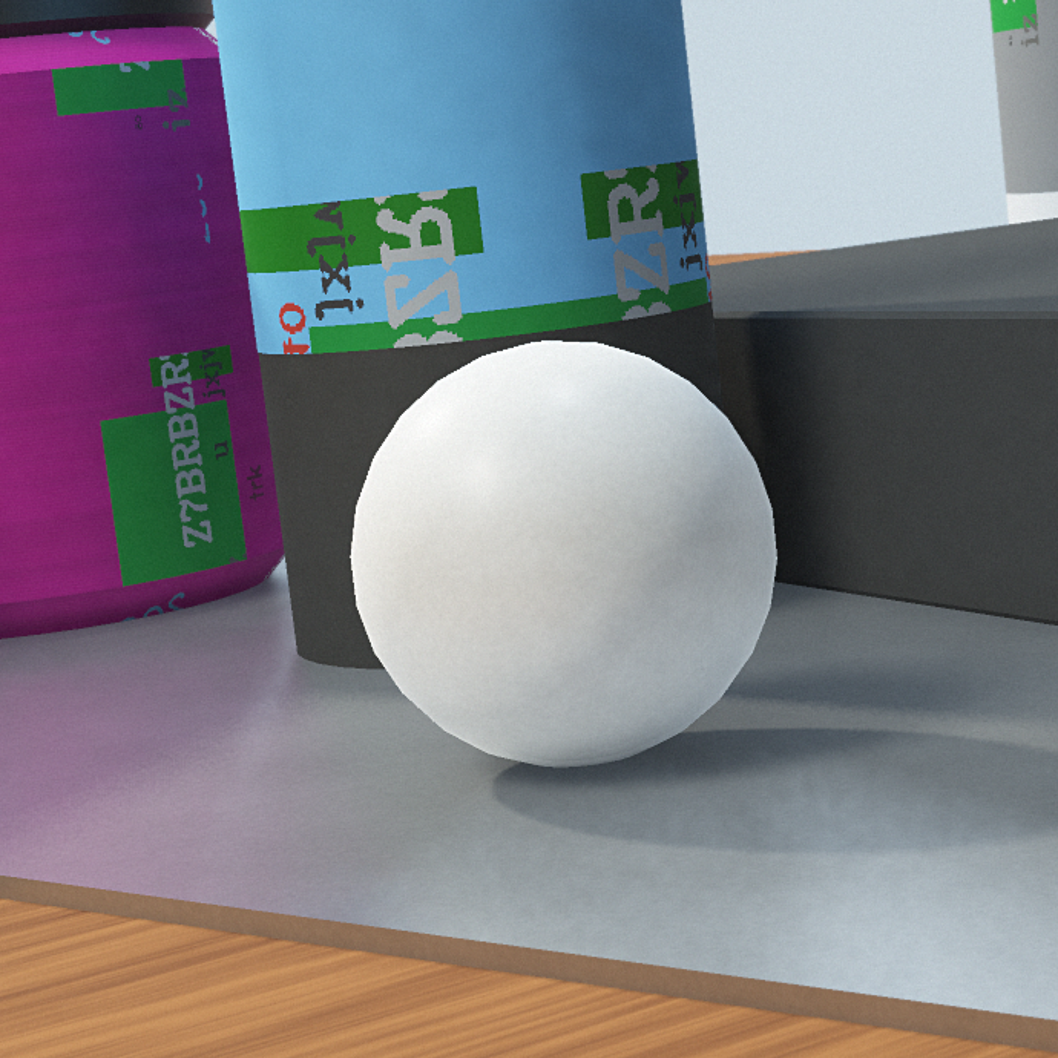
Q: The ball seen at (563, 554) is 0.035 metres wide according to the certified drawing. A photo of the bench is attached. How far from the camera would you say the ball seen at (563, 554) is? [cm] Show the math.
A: Actual span ≈ 3.5 cm (from the question)
Edge pixels: (414, 405), (713, 704)
Apparent span = √((713 − 414)² + (704 − 405)²) = 423 px
Focal length ≈ 2870 px
Distance from the camera = focal length × actual span ÷ apparent span = 2870 × 3.5 ÷ 423 = 23.7 cm
